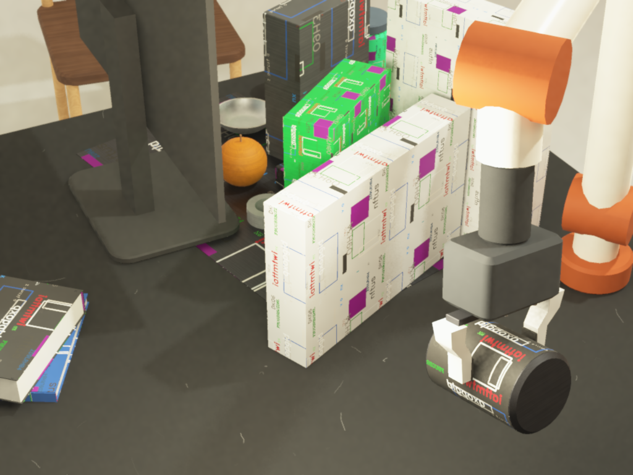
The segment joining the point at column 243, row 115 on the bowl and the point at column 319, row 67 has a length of 20 cm.
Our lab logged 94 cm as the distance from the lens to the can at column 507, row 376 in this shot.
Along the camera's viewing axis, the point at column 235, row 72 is 268 cm out.
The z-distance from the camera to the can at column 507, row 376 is 94 cm.
